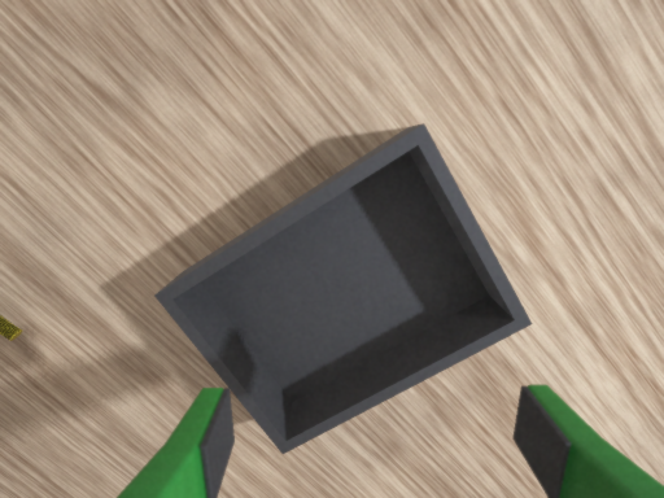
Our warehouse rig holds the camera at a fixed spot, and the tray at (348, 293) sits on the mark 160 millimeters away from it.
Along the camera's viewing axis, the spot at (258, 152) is 148 millimeters out.
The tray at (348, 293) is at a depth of 160 millimeters.
